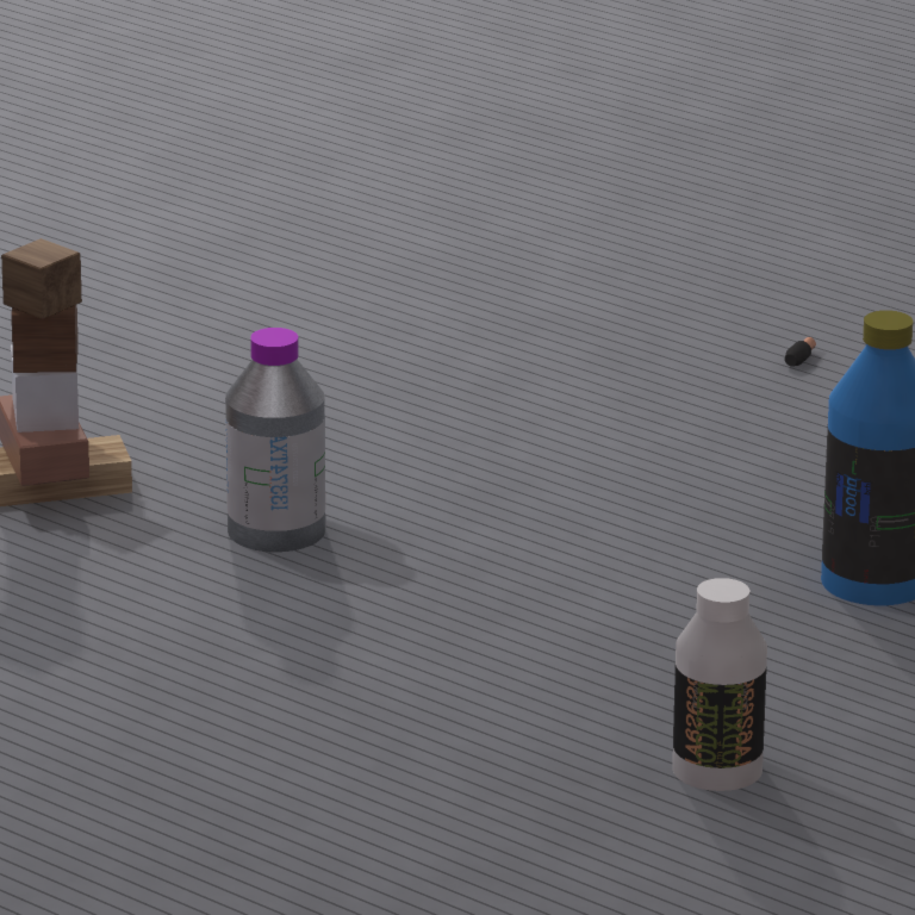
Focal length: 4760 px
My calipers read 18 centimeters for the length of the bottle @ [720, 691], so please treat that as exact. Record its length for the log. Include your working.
True size = 18.0 cm (from the question)
No estimate is needed, so the answer is 18.0 cm.
